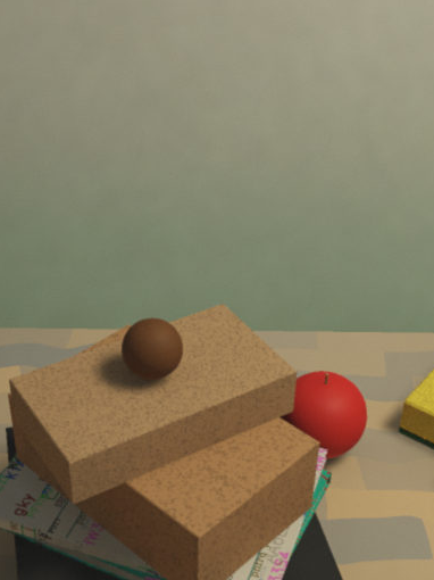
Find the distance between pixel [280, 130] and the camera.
1052 mm
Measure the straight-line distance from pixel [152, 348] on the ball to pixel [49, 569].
178 mm
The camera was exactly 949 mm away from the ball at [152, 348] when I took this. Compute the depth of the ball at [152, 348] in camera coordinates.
949 mm
